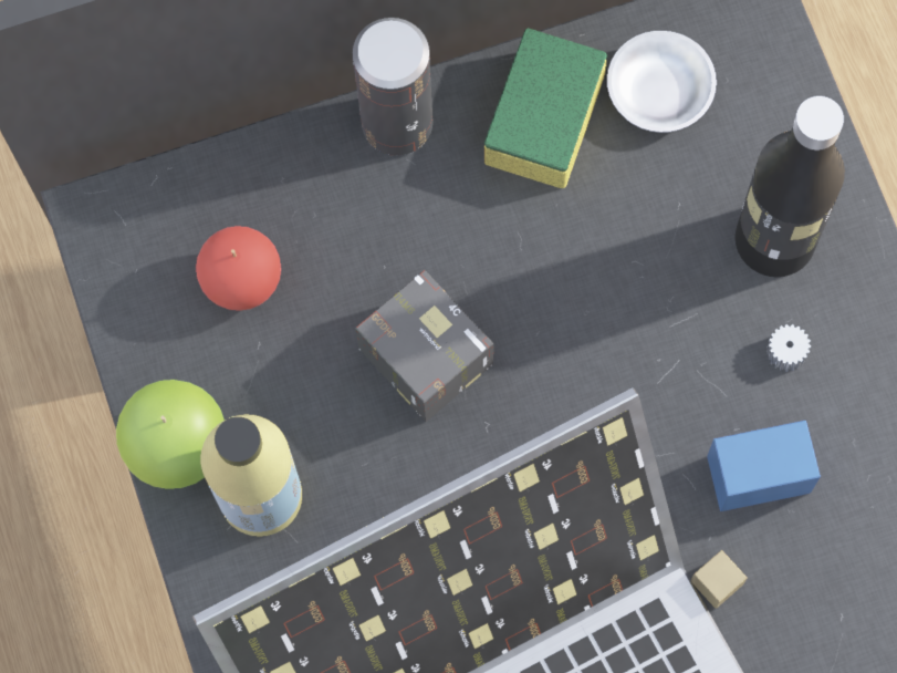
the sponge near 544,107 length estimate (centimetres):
10
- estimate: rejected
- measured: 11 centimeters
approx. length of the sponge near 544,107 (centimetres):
11
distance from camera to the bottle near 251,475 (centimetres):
158
